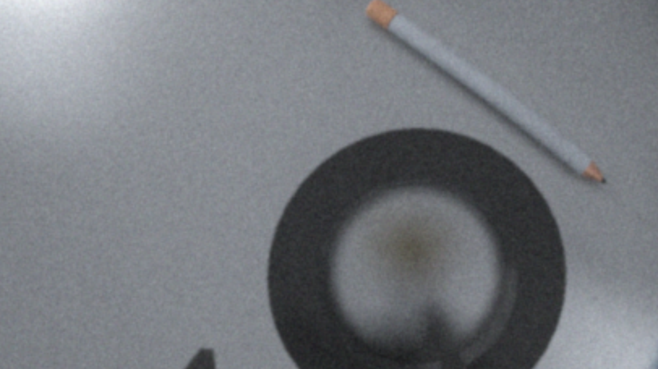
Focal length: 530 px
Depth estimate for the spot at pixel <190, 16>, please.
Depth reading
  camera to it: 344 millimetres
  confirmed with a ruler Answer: 344 millimetres, as you mentioned.
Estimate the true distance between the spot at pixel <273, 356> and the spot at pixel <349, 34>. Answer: Straight line: 204 millimetres.
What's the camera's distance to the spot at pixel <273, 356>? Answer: That's 310 millimetres.
